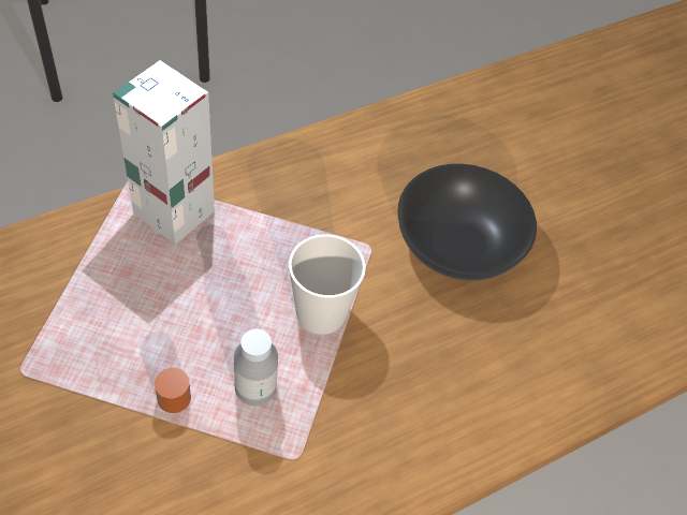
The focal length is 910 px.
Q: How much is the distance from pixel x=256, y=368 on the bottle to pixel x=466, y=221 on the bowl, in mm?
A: A string stretched from pixel x=256, y=368 on the bottle to pixel x=466, y=221 on the bowl would measure 363 millimetres.
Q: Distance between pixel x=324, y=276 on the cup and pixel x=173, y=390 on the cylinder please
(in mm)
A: Straight-line distance, pixel x=324, y=276 on the cup to pixel x=173, y=390 on the cylinder: 215 millimetres.
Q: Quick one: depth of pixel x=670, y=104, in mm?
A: The z-distance from the camera to pixel x=670, y=104 is 1283 millimetres.
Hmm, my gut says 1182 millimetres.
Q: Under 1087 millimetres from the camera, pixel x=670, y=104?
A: no
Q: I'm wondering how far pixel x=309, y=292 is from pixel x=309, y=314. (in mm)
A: The 3D distance between pixel x=309, y=314 and pixel x=309, y=292 comes to 52 millimetres.
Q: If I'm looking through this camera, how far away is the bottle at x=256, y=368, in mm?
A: The bottle at x=256, y=368 is at a depth of 900 millimetres.
